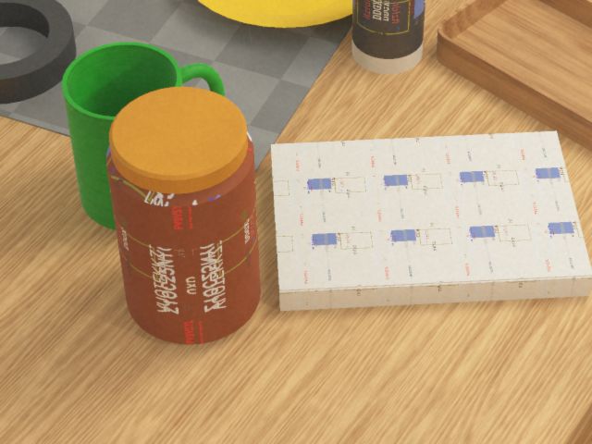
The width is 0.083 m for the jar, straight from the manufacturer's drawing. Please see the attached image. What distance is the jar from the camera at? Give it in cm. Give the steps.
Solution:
Real size ≈ 8.3 cm (as stated)
Edges: (115, 219), (256, 211)
Size in the image = sqrt((256 - 115)^2 + (219 - 211)^2) = 141 px
Focal length ≈ 1520 px
Distance from the camera = focal length * real size / size in the image = 1520 * 8.3 / 141 = 89.5 cm
